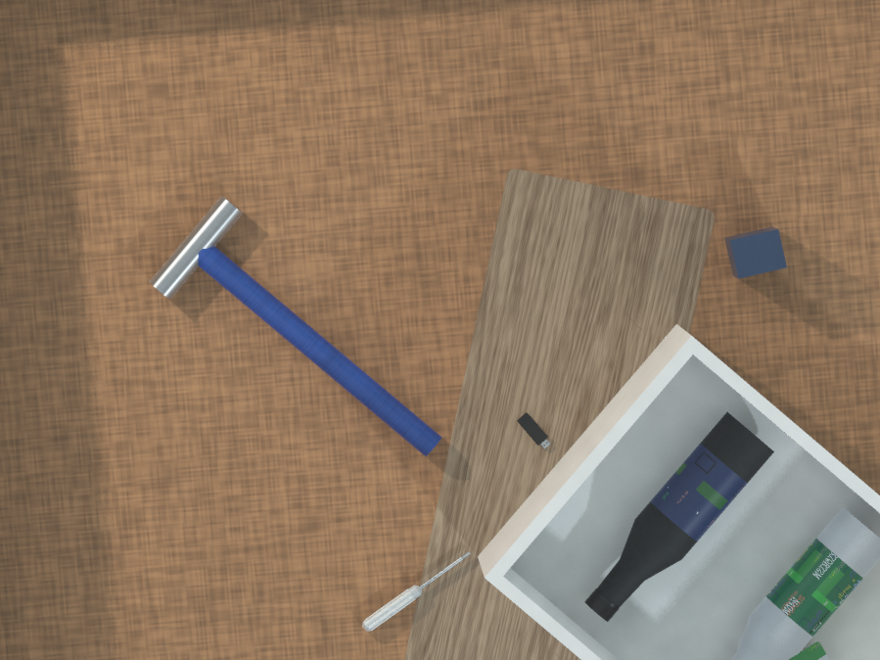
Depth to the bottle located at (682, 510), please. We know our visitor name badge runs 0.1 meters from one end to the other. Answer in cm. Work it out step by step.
Real size ≈ 23.1 cm
Edges: (595, 612), (750, 431)
Size in pixels = √((750 - 595)² + (612 - 431)²) = 238 px
Focal length ≈ 4390 px
Distance from the camera = focal length × real size / size in pixels = 4390 × 23.1 / 238 = 426.1 cm
